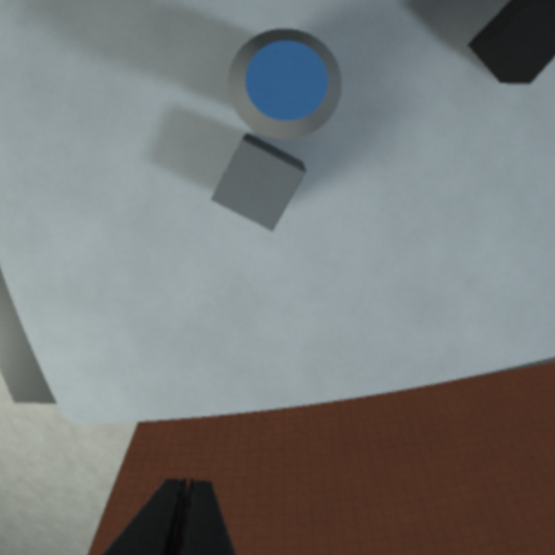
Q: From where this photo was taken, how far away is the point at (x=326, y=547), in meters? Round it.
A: 0.5 meters.
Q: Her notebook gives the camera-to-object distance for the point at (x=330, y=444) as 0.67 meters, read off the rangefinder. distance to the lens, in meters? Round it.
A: 0.67 meters.
